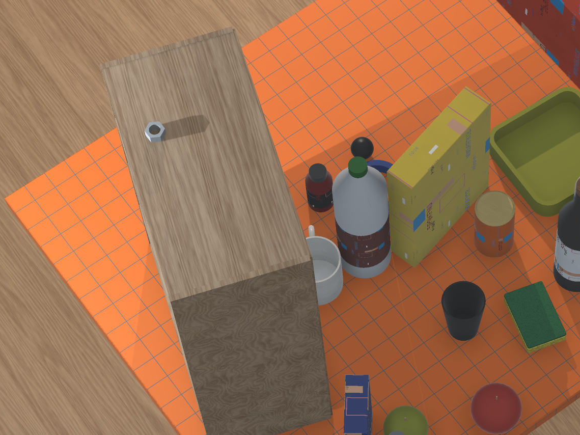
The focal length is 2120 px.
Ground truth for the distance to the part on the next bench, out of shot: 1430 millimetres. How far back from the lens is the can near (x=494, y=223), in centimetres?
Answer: 344
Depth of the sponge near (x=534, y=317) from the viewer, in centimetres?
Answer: 346
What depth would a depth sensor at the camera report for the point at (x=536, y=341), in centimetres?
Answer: 344
